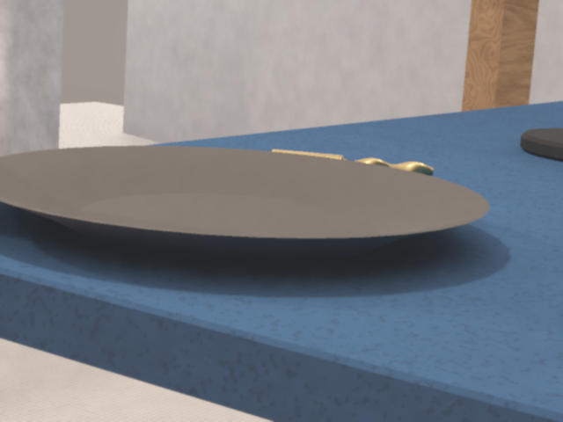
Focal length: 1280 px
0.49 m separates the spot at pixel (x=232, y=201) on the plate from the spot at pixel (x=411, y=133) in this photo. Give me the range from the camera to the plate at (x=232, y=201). 0.78 m
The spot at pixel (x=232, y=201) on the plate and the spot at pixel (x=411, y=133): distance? 0.49 m
